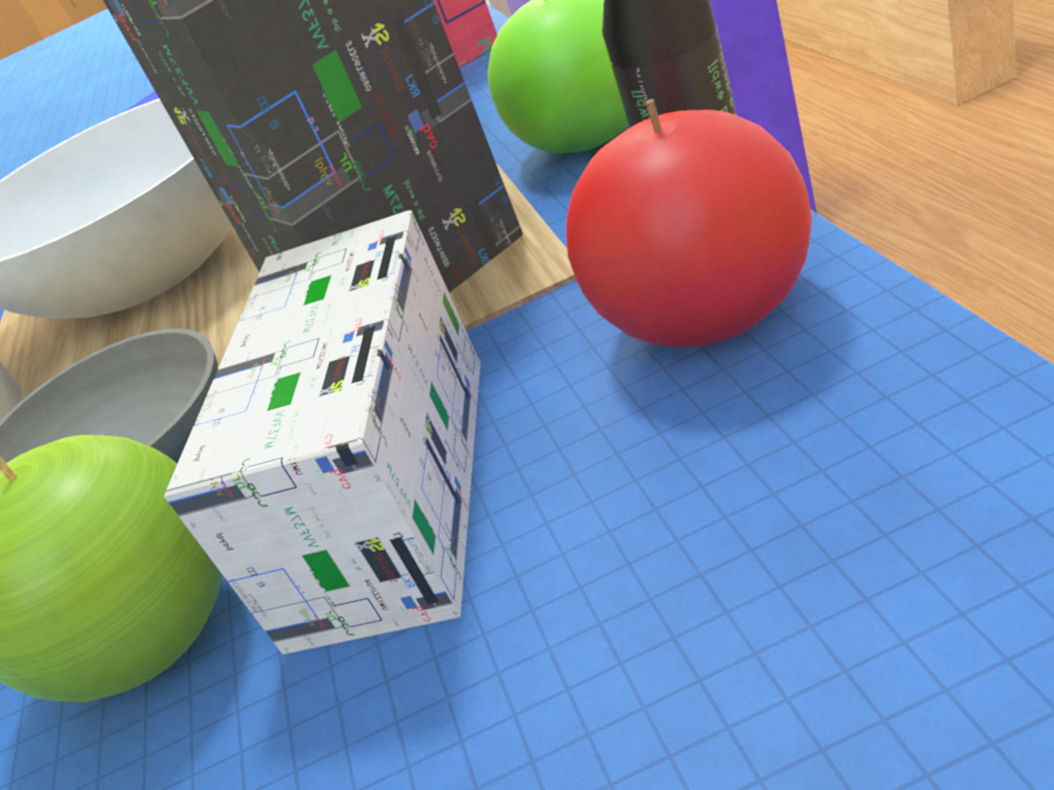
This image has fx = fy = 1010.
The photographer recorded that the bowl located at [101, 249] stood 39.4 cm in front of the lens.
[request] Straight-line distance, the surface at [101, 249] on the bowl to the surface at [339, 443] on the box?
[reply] Straight line: 23.2 cm.
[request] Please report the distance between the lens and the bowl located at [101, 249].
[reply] It's 39.4 cm.
